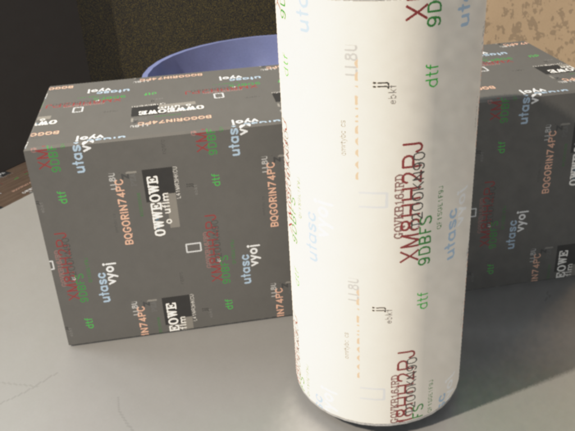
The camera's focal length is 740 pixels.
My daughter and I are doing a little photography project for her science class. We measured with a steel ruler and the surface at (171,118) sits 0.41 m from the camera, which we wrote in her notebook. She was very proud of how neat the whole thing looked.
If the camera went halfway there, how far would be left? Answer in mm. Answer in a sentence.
It works out to 205 mm.
